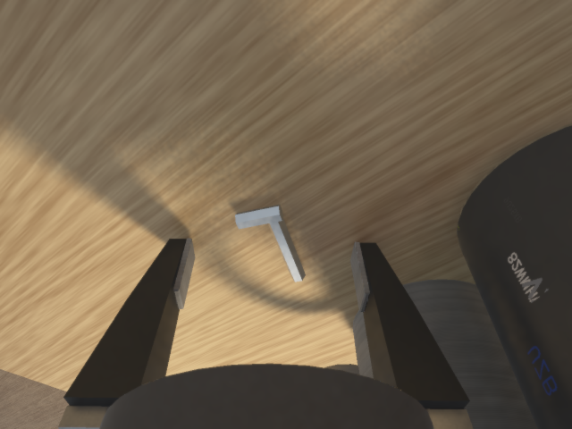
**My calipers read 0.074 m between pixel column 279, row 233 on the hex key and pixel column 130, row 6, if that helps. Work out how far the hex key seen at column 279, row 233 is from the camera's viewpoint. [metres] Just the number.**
0.126

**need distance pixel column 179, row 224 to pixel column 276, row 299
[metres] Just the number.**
0.055

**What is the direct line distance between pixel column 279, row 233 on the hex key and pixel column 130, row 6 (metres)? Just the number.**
0.074

